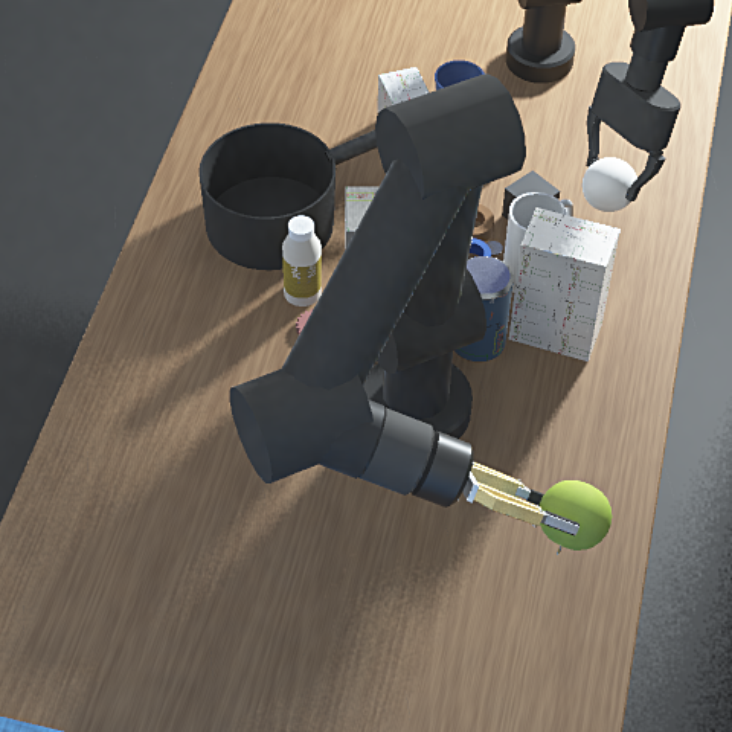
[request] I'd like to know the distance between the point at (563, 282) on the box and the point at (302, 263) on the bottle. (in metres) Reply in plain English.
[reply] roughly 0.31 m
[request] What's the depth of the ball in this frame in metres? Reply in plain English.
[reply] Looks like 2.01 m.
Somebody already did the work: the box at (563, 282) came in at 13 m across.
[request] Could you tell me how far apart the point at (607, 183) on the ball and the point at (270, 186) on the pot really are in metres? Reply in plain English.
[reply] That's roughly 0.44 m.
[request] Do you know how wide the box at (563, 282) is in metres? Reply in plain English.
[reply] Roughly 0.1 m. The 13 m figure must have the wrong number or unit.
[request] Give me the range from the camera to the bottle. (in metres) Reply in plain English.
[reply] 1.98 m.
